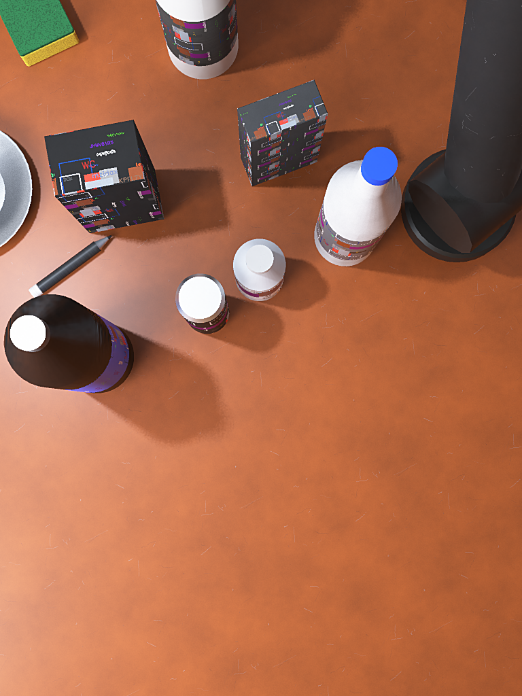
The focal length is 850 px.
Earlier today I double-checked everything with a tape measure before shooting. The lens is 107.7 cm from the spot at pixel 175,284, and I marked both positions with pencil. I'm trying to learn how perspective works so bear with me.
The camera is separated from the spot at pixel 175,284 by 107.7 cm.
